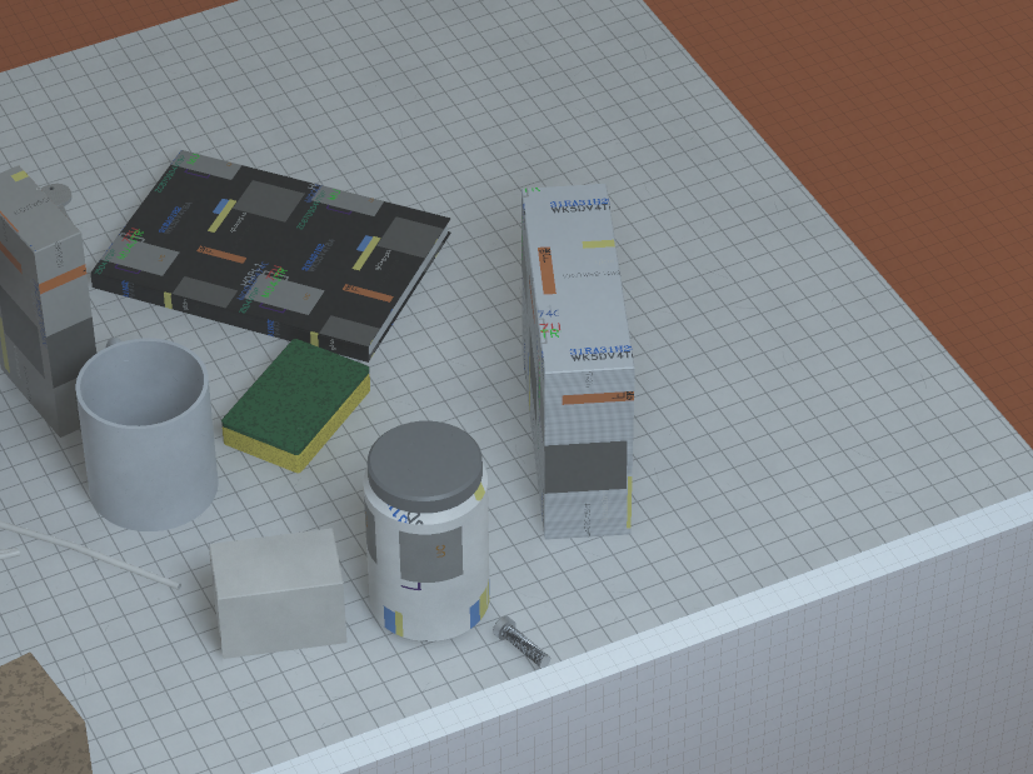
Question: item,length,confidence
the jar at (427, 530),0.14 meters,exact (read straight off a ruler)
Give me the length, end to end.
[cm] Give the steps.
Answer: Physical size = 14.0 cm (as stated)
Answer: 14.0 cm
